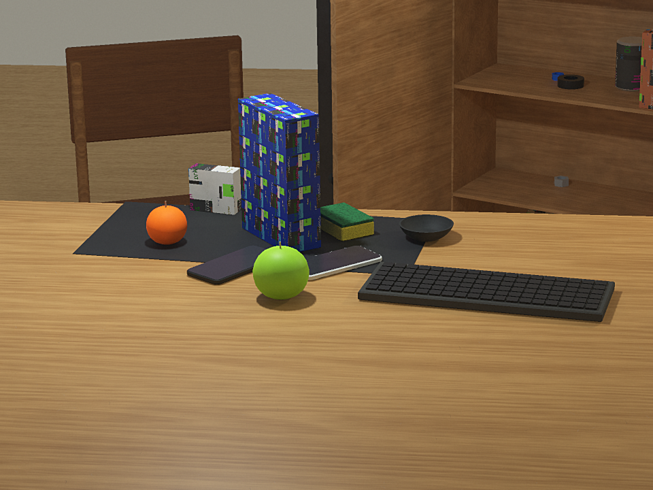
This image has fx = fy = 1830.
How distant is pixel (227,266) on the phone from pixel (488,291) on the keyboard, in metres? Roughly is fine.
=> 0.4 meters.
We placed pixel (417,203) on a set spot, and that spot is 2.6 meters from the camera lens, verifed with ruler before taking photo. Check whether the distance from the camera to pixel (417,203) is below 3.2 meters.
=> Yes.
